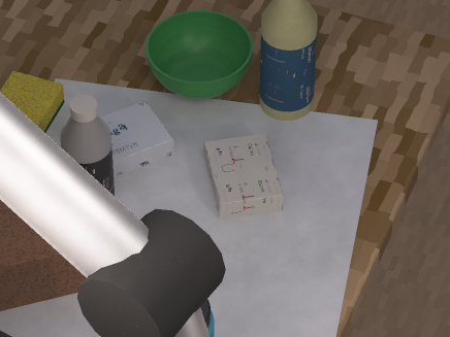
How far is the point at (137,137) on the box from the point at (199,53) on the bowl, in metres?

~0.18 m.

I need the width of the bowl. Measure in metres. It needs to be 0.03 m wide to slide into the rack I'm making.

~0.12 m.

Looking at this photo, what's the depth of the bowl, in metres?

~2.43 m.

